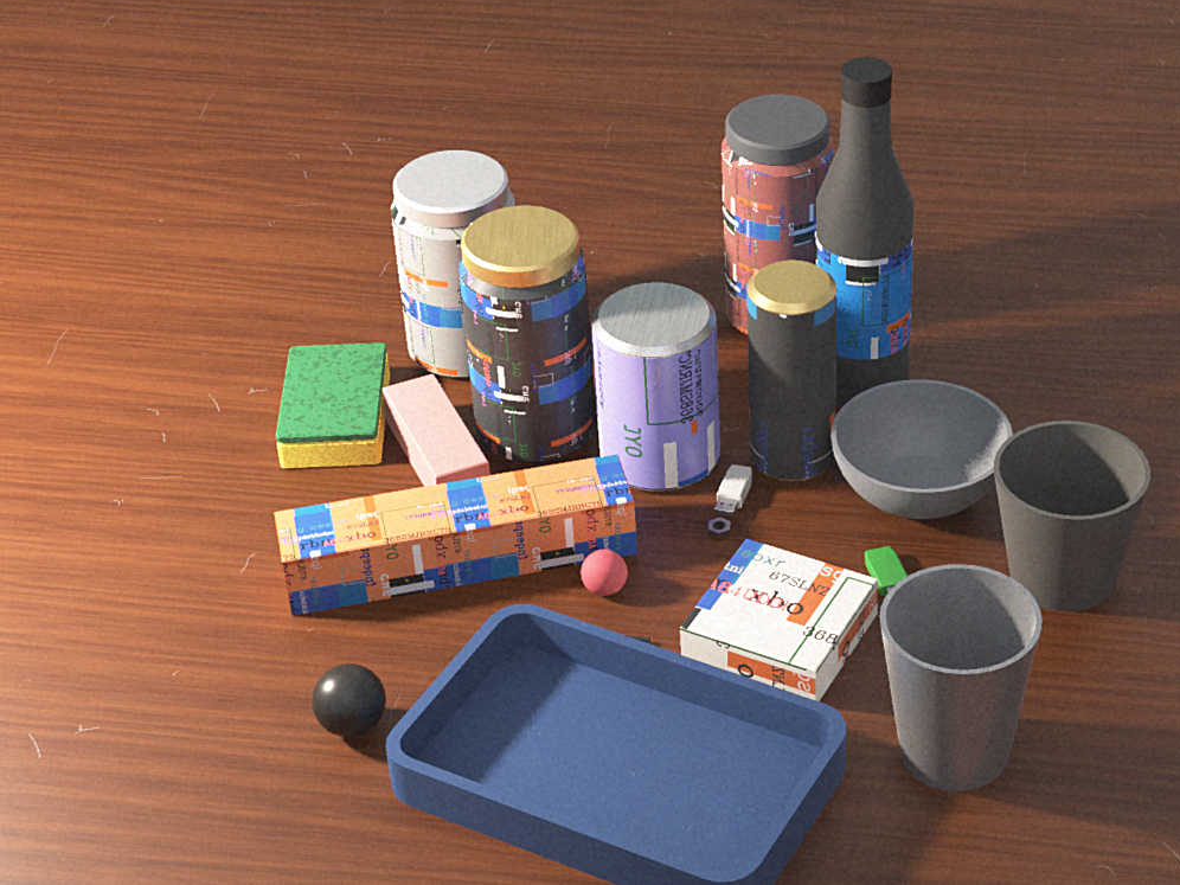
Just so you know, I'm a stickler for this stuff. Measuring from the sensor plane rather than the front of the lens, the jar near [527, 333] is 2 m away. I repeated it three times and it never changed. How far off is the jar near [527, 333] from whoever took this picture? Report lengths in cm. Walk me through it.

Distance = 200.0 cm (as stated)
So the depth is 200.0 cm.
